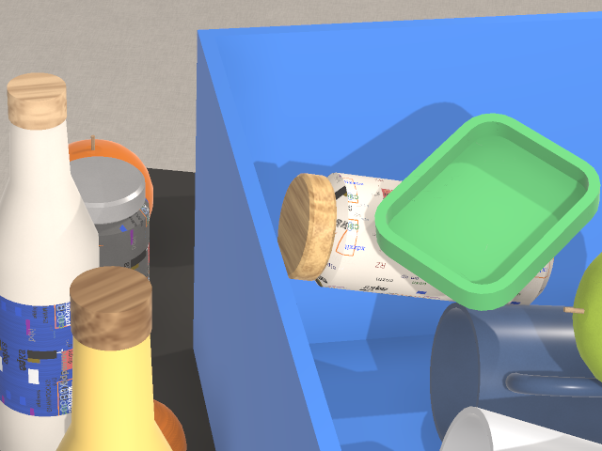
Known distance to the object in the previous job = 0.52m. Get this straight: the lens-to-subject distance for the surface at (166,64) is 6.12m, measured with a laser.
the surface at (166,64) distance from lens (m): 6.12
